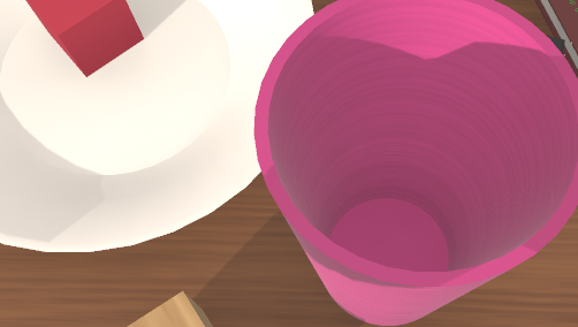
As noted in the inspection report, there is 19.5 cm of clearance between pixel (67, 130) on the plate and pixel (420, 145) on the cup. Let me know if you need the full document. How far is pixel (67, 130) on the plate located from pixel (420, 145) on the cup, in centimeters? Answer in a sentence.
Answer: The Euclidean distance from pixel (67, 130) on the plate to pixel (420, 145) on the cup measures 19.5 cm.
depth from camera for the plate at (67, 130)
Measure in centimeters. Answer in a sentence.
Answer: The plate at (67, 130) is at a depth of 36 cm.
